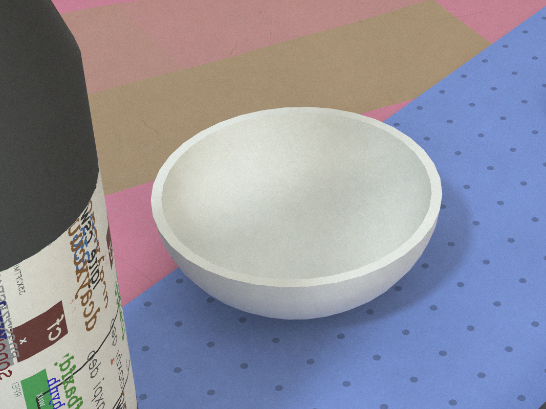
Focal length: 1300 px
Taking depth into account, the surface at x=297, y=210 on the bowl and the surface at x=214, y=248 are 3.2 cm apart.
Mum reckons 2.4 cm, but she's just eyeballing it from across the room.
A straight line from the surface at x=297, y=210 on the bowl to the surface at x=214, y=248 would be 3.2 cm long.
